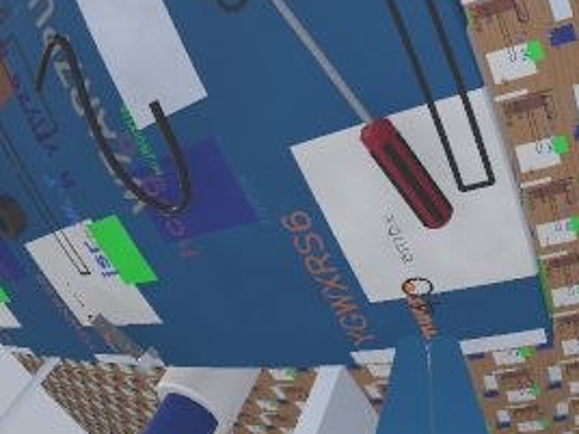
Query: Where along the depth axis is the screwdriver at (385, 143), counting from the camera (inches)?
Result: 8 inches
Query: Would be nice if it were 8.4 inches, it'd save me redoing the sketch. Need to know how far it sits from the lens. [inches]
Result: 8 inches
